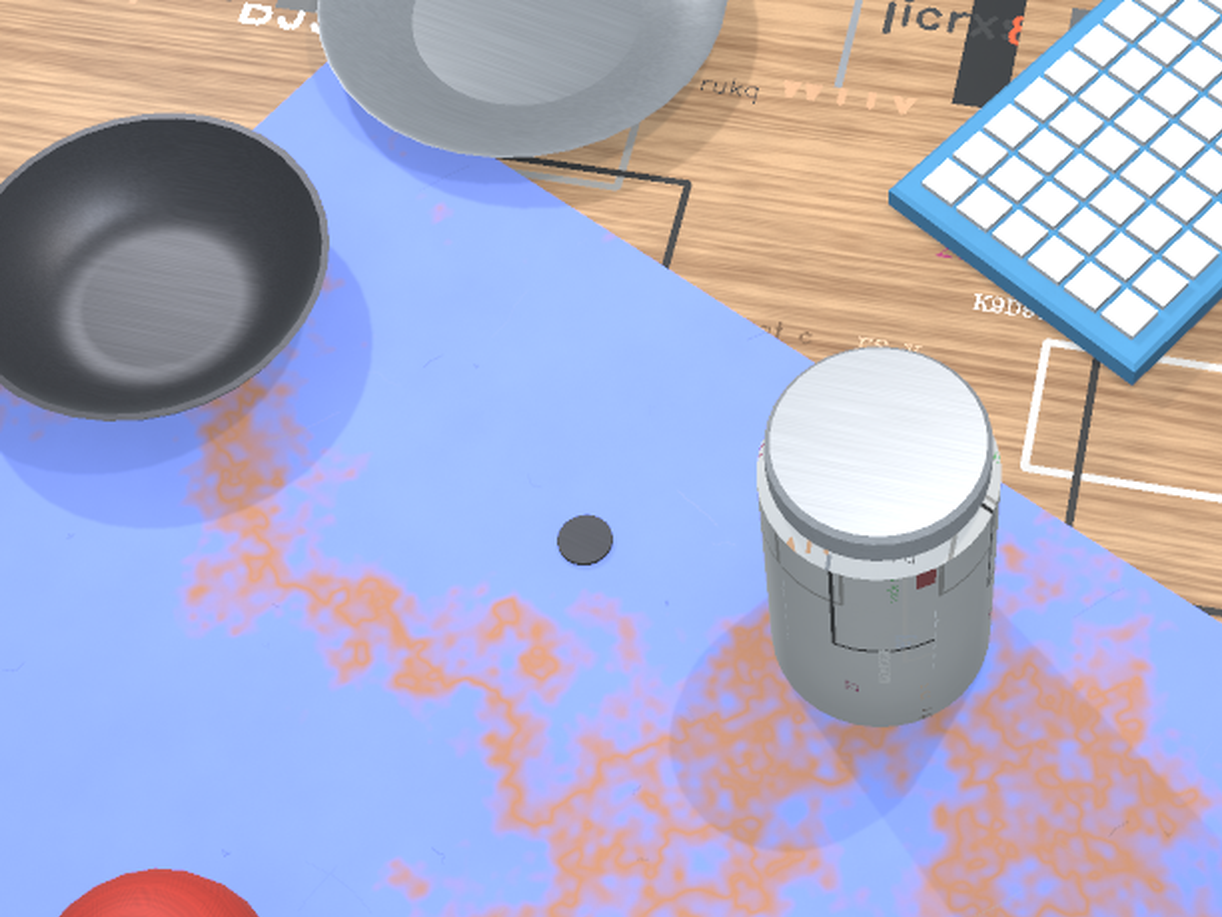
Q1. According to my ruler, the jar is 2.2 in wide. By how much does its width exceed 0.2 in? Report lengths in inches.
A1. 2

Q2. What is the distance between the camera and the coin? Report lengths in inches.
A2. 27.2

